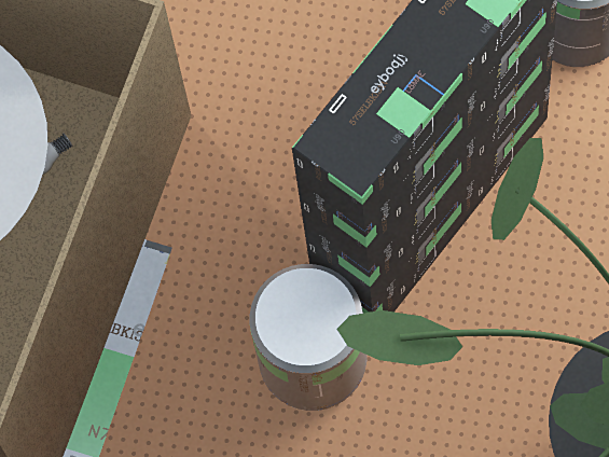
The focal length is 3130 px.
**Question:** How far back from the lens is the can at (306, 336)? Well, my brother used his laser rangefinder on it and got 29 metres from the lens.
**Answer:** Roughly 2.04 metres. The 29 metres figure must have the wrong number or unit.

